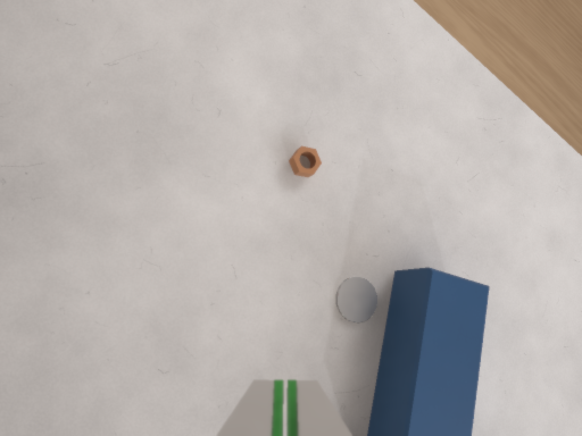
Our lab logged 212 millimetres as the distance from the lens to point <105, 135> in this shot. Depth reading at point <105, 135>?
That's given as 212 millimetres.

